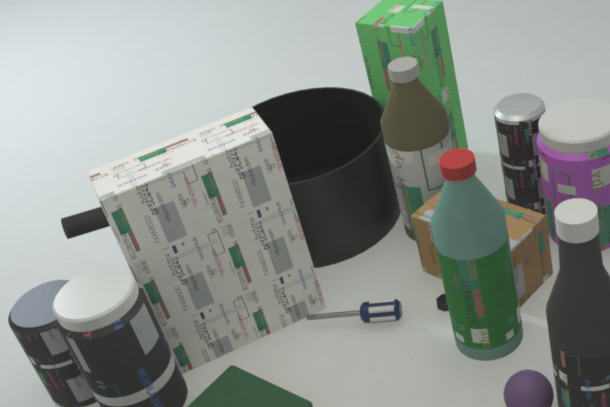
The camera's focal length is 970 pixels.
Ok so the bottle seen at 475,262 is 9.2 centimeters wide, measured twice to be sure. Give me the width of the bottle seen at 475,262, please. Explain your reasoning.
Actual size ≈ 9.2 cm (as stated)
There's nothing to calculate: the width is 9.2 cm.
